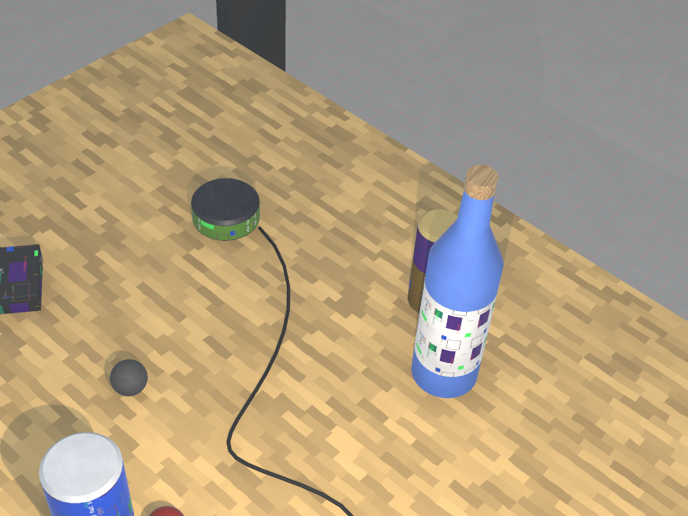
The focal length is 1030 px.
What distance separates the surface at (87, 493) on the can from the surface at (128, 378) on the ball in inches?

Around 7.7 inches

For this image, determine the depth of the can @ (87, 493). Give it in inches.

Around 36.4 inches

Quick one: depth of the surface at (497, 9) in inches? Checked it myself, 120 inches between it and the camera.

120 inches

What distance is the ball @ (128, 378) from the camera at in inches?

Around 43.7 inches

